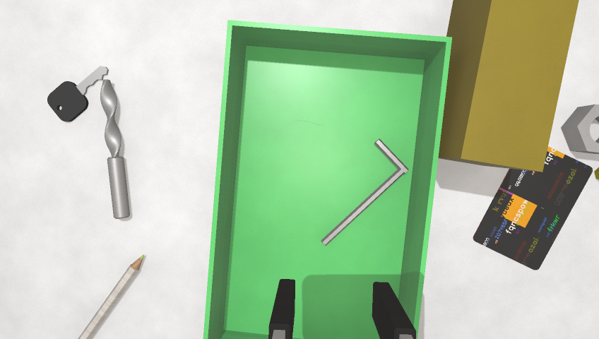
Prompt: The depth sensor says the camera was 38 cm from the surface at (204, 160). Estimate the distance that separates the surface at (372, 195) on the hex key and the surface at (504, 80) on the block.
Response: about 15.4 cm

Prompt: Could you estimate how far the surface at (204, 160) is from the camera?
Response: 38 cm

